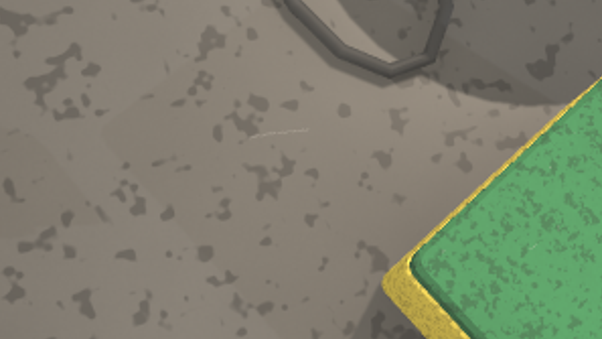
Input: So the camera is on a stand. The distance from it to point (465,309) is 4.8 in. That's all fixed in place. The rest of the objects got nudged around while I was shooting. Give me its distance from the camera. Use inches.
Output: 4.8 in
